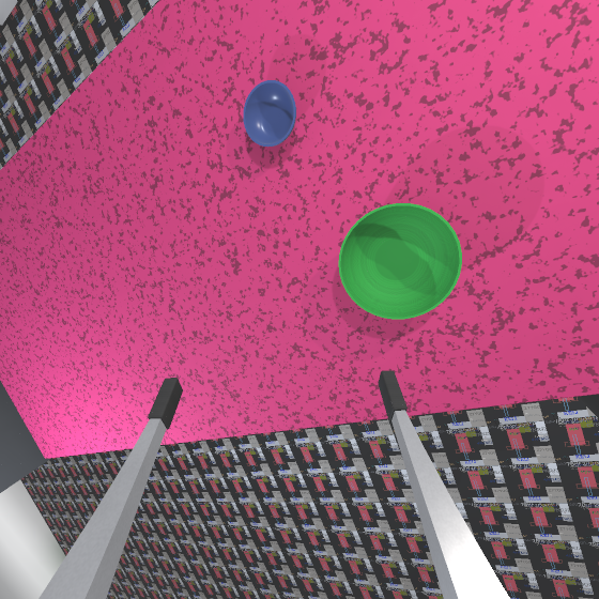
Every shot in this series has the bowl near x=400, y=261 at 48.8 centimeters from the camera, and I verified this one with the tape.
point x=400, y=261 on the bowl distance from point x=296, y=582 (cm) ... 327.5
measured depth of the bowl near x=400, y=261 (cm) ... 48.8
